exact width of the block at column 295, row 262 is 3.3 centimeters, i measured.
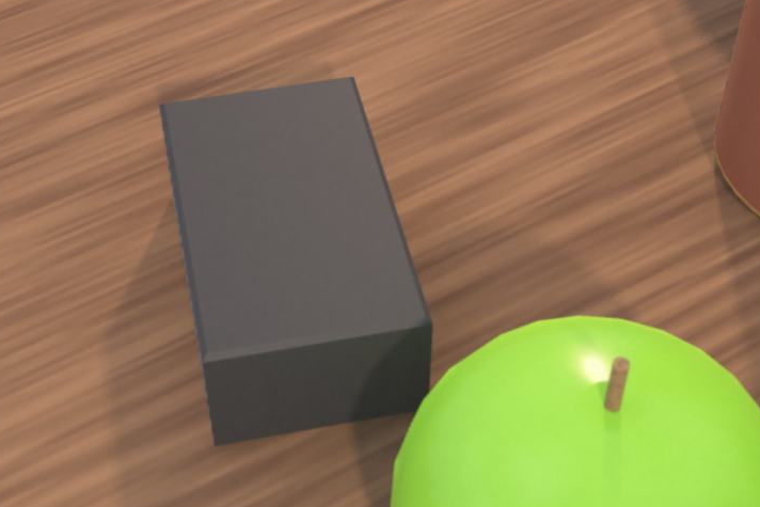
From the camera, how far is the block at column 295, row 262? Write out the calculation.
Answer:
Actual size = 3.3 cm (given)
Edges: (186, 275), (405, 238)
Apparent size = sqrt((405 - 186)^2 + (275 - 238)^2) = 222 px
Focal length: about 1370 px
Depth = focal length * actual size / apparent size = 1370 * 3.3 / 222 = 20.4 cm
